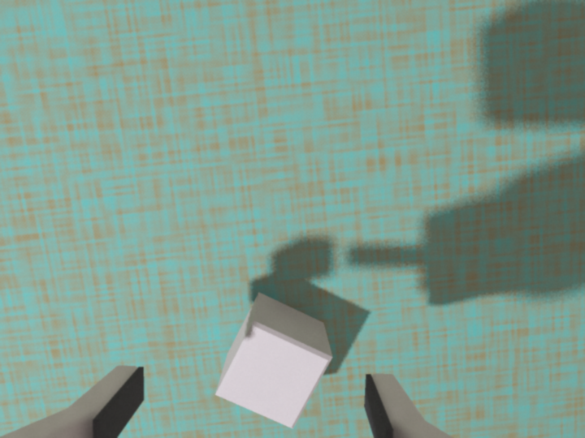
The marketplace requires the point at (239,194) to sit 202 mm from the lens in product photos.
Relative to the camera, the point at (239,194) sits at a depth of 148 mm.
